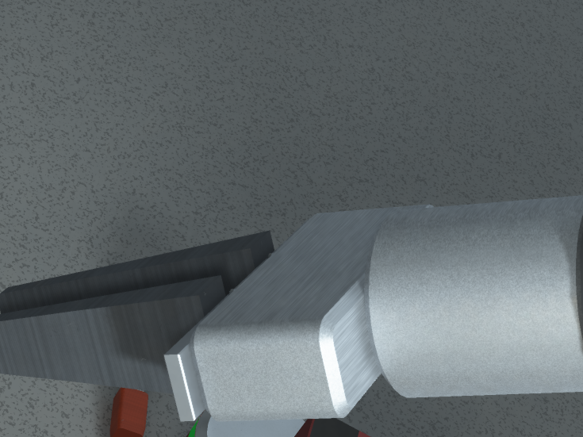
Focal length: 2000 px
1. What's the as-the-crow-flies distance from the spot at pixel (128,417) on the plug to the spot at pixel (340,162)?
12.8in or so.
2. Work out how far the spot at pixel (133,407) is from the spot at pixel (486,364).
Roughly 17.7in in a straight line.
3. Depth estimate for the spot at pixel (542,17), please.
About 62.2in.
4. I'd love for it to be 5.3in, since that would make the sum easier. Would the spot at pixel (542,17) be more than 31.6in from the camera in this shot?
yes
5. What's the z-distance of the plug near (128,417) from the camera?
I'd estimate 41.5in.
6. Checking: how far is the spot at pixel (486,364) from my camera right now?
25.2in or so.
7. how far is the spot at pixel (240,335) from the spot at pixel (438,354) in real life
That's roughly 2.5in.
